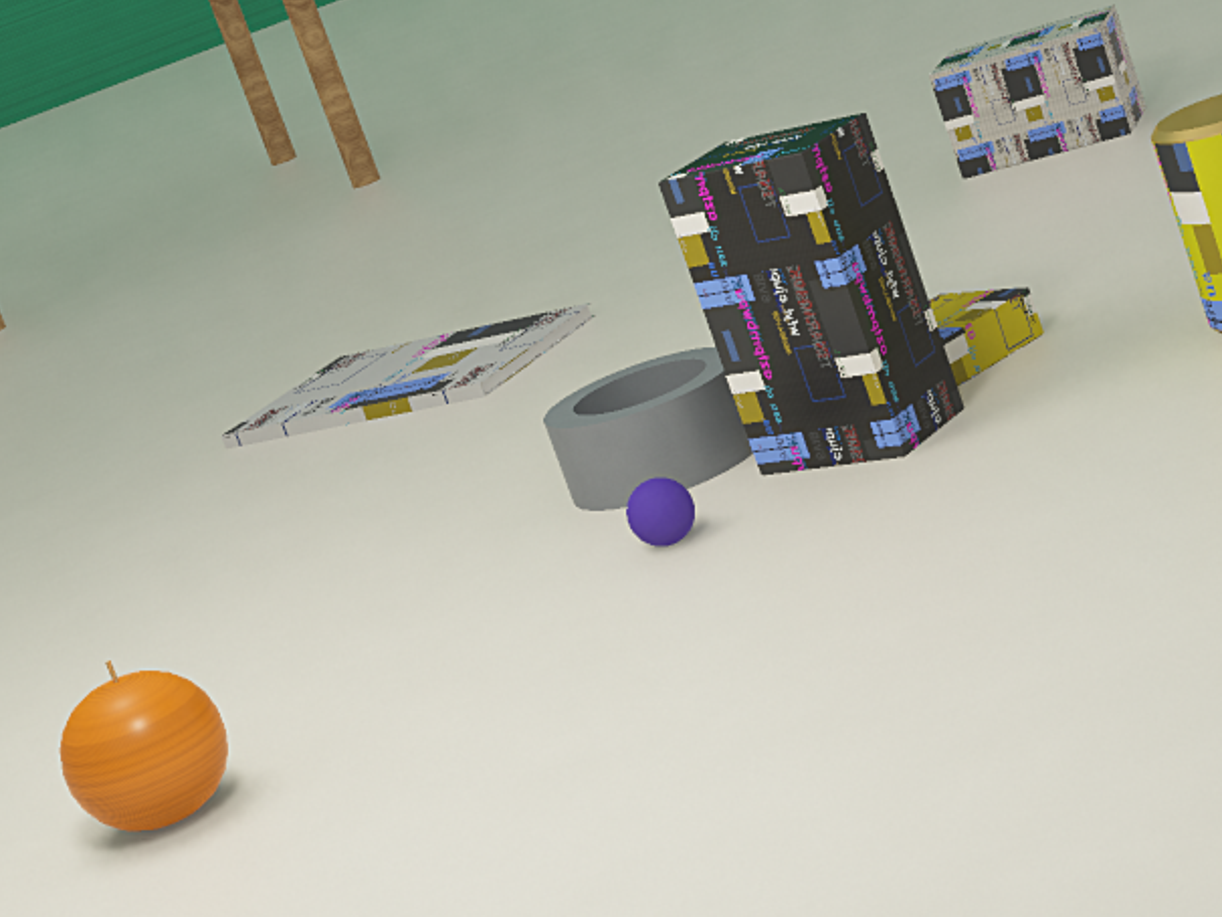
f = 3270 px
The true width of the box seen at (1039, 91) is 0.3 feet.
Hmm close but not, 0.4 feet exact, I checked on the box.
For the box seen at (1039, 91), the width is 0.4 feet.
